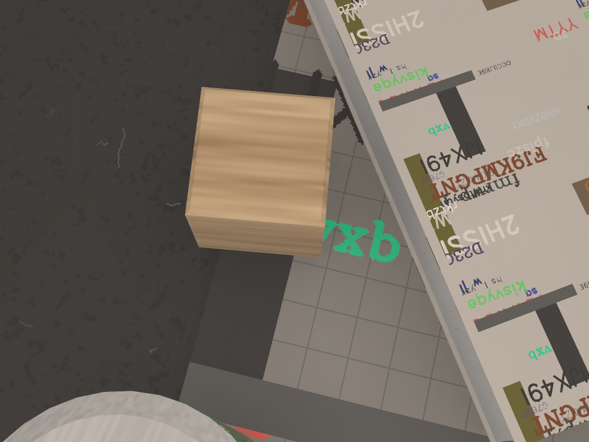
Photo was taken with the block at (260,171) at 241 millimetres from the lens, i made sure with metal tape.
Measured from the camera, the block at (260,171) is 241 millimetres away.
